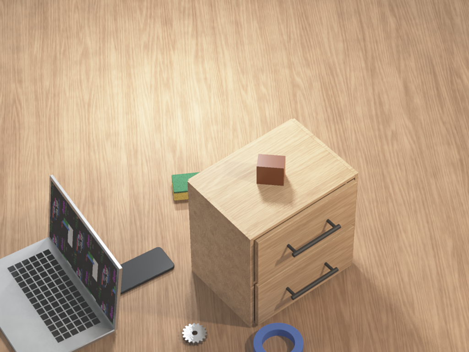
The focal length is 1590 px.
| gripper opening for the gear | 0.06 meters |
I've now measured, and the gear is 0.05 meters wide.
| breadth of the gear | 0.05 meters |
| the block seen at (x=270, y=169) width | 0.06 meters |
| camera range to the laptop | 3.36 meters |
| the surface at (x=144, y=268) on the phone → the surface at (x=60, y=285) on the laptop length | 0.18 meters |
